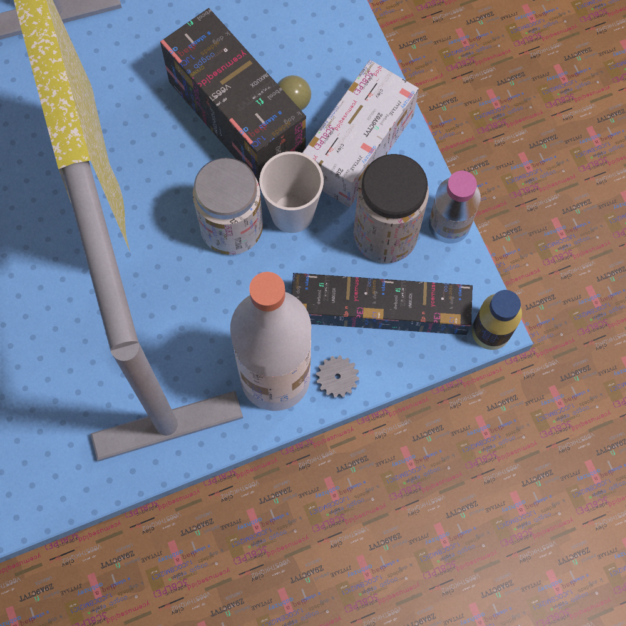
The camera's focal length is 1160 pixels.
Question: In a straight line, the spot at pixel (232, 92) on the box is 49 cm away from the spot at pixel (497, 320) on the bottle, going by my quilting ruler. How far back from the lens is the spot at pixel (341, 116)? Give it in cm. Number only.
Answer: 167

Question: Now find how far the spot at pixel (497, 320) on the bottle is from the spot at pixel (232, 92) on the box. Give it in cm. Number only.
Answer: 49

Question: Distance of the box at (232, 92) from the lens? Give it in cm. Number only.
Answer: 164

